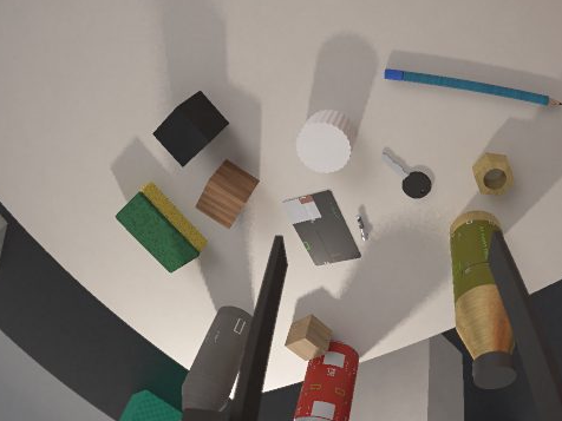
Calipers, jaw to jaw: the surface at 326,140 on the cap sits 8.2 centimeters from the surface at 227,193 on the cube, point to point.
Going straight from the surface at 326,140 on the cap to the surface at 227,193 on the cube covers 8.2 centimeters.
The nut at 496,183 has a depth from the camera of 23.7 centimeters.
